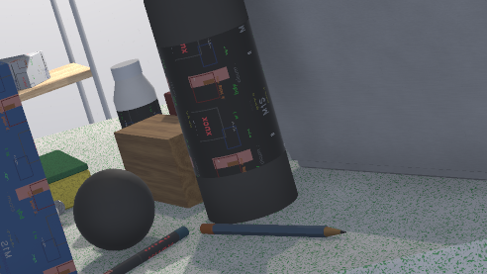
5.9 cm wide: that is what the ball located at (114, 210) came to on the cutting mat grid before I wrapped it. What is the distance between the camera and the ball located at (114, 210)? 87.6 cm
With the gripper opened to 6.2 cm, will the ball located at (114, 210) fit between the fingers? yes
